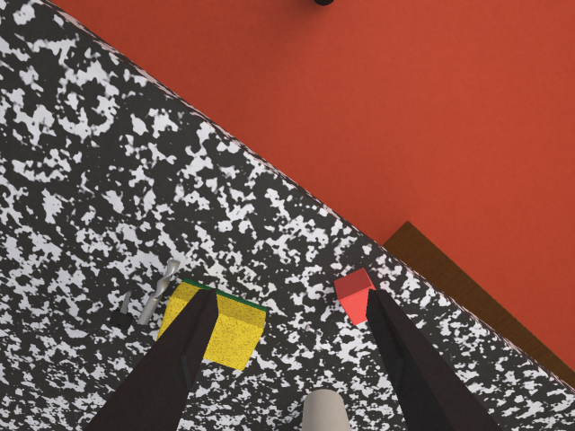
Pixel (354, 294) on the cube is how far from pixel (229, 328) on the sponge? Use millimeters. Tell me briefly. Going straight from pixel (229, 328) on the sponge to pixel (354, 294) on the cube covers 125 mm.
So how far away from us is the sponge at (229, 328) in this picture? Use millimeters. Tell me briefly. The sponge at (229, 328) sits 257 mm from the camera.
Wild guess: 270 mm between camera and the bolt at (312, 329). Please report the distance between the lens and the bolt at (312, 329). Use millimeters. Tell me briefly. The distance between the lens and the bolt at (312, 329) is 292 mm.
